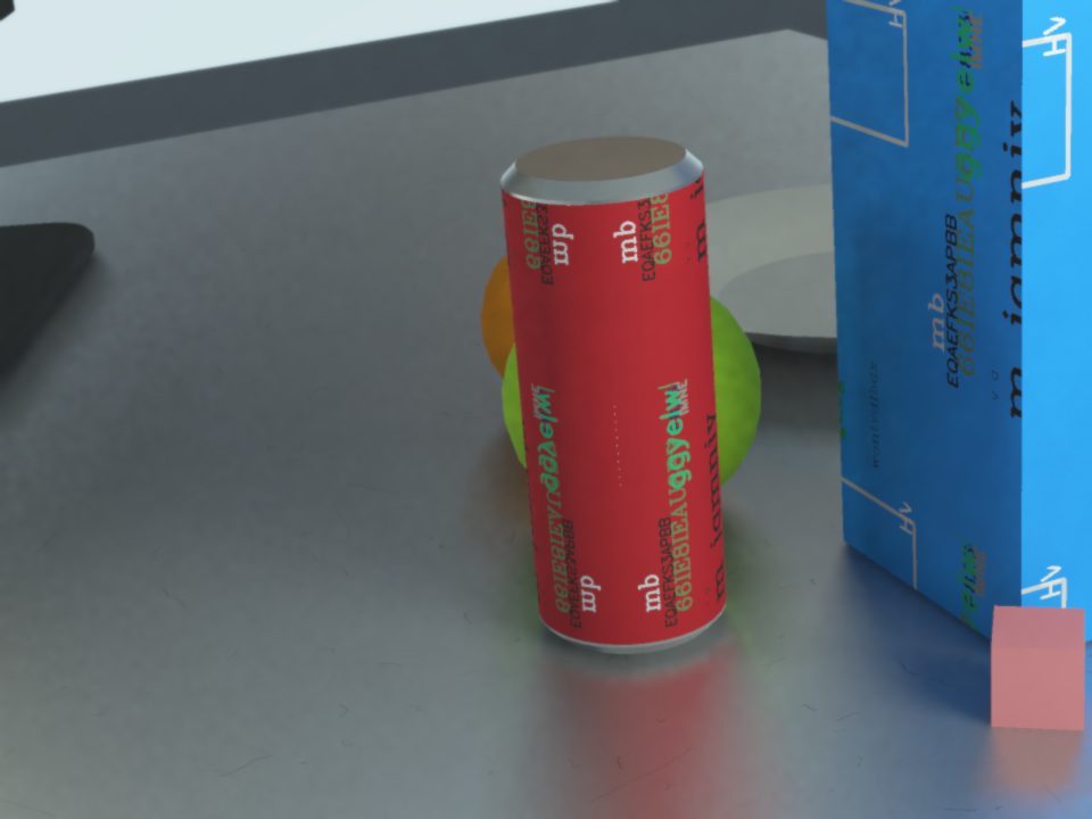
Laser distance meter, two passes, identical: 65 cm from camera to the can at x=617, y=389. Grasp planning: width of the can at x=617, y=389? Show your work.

Depth = 65.0 cm, as given
Endpoints: (521, 403), (715, 387)
Size in pixels = √((715 - 521)² + (403 - 387)²) = 195 px
Focal length ≈ 2140 px
Real size = depth × size in pixels / focal length = 65.0 × 195 / 2140 = 5.9 cm
